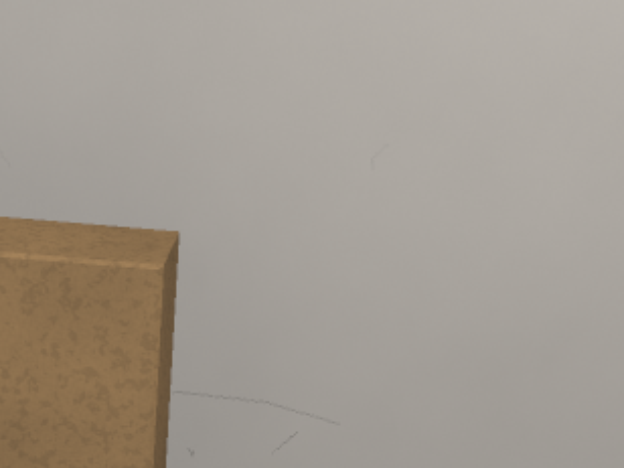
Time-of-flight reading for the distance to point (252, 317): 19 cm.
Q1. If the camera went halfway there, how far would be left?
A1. That would be 9.5 cm.

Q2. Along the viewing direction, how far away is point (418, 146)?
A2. The depth is 18.6 cm.

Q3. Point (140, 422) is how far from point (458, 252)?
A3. Straight line: 10.3 cm.

